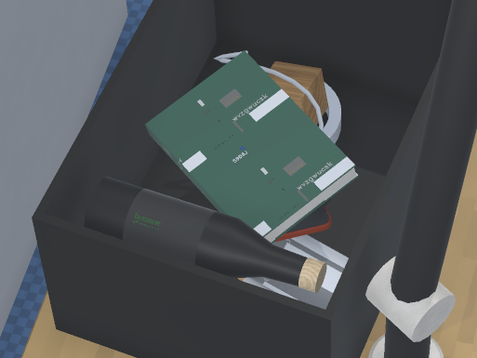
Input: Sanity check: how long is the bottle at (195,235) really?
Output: 0.24 m
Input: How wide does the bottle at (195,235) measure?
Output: 0.05 m
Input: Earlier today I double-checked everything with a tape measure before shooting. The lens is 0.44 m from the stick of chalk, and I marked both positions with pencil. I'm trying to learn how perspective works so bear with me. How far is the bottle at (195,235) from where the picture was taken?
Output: 2.01 m
